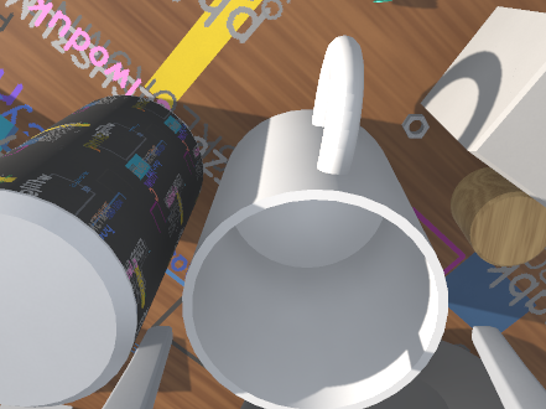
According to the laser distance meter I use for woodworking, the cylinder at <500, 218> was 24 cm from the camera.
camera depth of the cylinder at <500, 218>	24 cm
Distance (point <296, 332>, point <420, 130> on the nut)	11.1 cm
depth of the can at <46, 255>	14.5 cm
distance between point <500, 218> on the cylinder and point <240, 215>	13.2 cm
